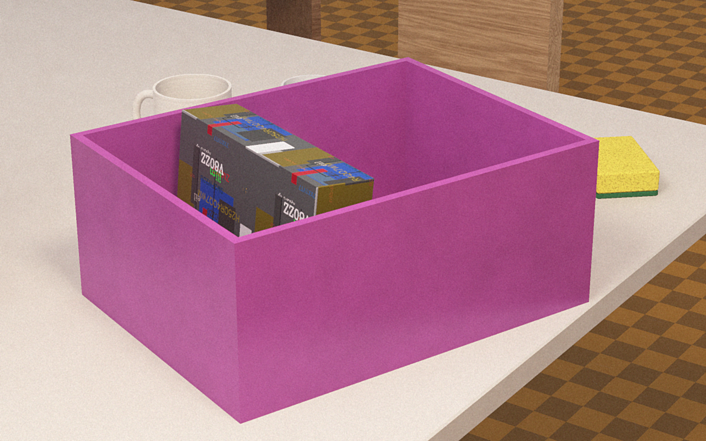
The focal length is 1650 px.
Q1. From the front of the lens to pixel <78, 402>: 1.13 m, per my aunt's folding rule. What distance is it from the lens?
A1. That's 1.13 m.

